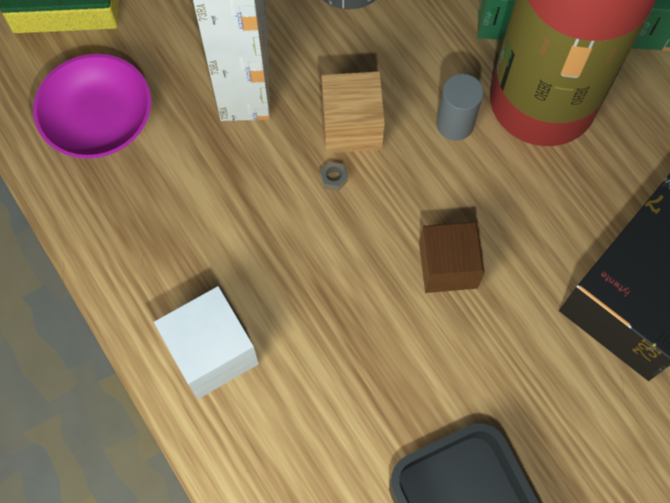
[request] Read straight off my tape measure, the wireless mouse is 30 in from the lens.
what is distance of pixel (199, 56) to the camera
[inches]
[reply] 32.4 in
